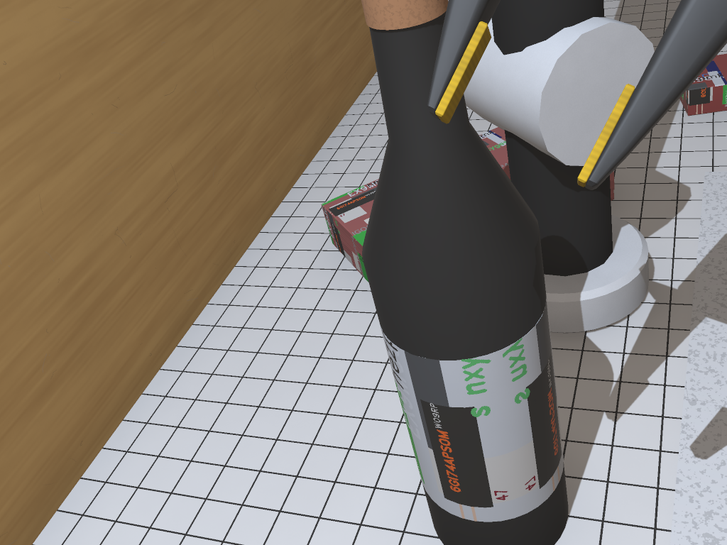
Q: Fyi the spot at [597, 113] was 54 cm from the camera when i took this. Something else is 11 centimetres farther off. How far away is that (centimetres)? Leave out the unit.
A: 65
